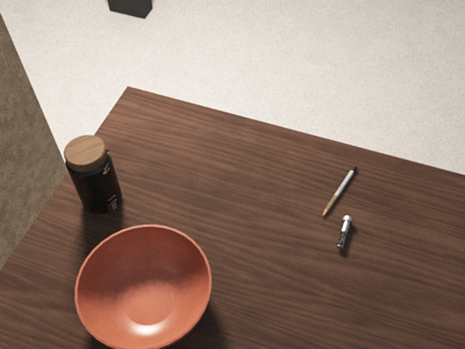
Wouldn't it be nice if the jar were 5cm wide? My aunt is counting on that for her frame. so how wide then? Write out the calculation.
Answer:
Distance ≈ 71.3 cm
Edges: (73, 182), (113, 165)
Span in pixels = √((113 - 73)² + (182 - 165)²) = 43 px
Focal length ≈ 510 px
True span = distance × span in pixels / focal length = 71.3 × 43 / 510 = 6.0 cm
